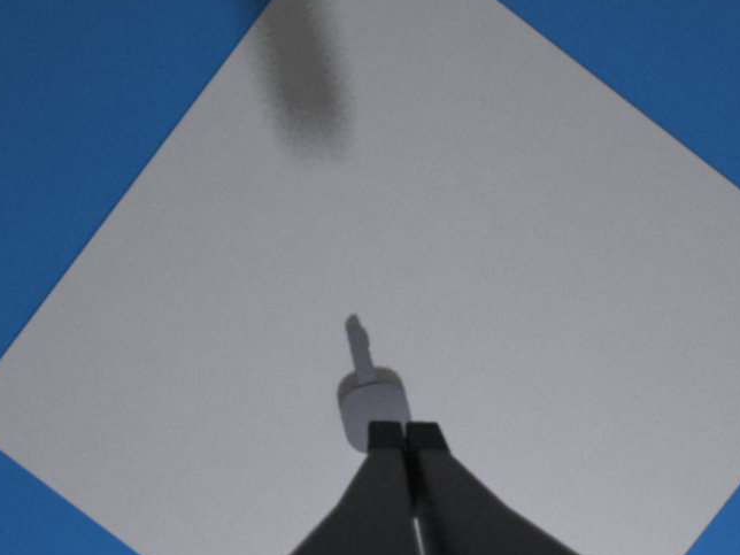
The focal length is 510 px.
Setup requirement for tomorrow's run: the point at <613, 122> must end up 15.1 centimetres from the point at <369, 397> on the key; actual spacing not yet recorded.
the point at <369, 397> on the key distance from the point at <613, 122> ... 14.5 centimetres
